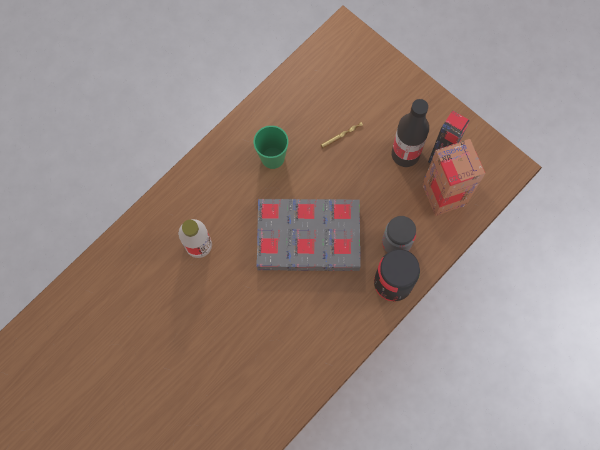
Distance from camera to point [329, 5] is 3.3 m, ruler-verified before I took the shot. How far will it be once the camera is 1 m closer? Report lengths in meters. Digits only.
2.3
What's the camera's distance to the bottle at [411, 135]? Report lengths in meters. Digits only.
2.03
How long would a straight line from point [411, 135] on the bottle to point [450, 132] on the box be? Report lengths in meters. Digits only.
0.1
